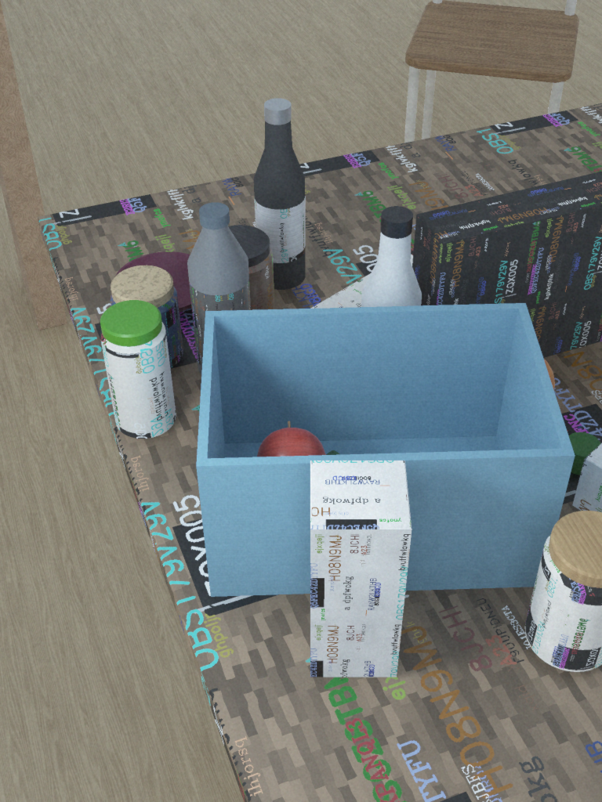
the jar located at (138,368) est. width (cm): 6.2
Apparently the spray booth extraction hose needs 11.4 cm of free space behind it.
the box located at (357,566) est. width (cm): 7.1
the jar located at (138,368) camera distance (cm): 99
